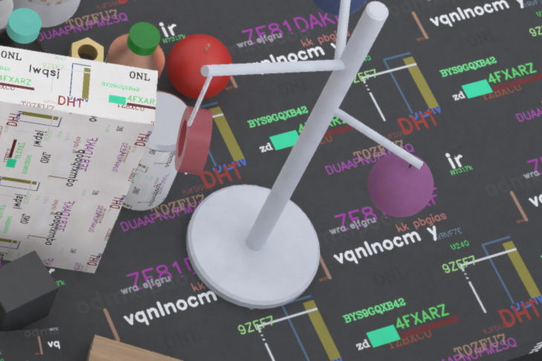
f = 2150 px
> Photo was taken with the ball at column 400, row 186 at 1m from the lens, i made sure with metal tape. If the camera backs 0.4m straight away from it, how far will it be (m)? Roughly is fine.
1.4m
